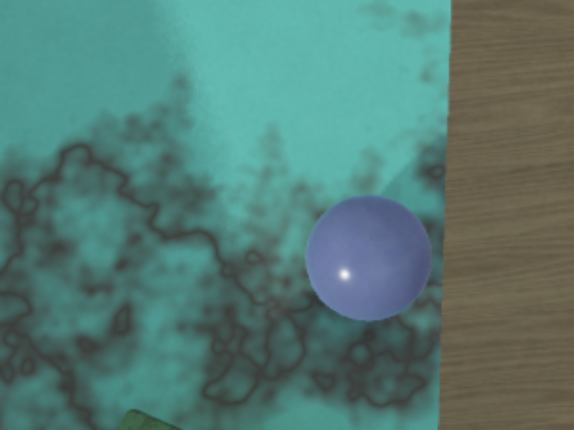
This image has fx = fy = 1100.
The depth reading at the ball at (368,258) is 35.2 centimeters.
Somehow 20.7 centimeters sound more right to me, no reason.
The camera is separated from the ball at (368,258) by 35.2 centimeters.
